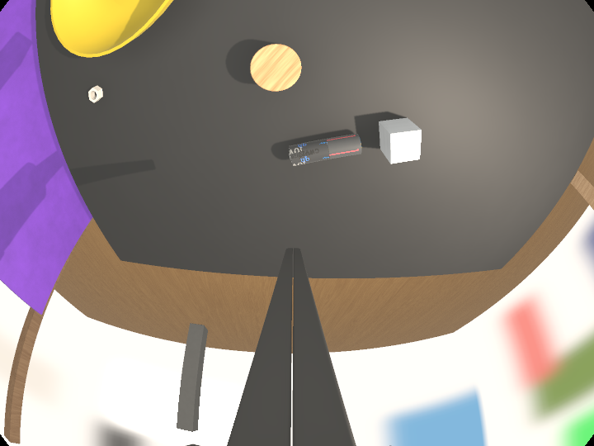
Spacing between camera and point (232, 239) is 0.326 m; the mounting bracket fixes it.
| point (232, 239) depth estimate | 0.326 m. |
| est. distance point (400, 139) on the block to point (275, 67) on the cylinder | 0.126 m. |
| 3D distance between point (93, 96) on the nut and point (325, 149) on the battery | 0.268 m. |
